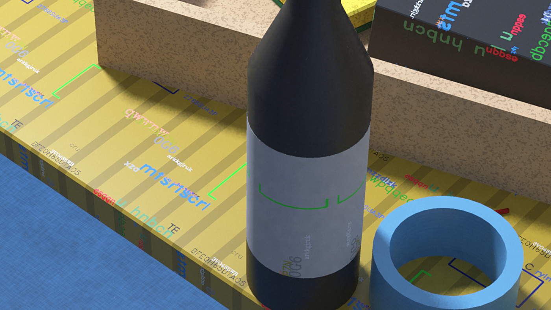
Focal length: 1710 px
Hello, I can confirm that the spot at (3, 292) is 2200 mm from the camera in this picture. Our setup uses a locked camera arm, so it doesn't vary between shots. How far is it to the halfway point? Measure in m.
1.1
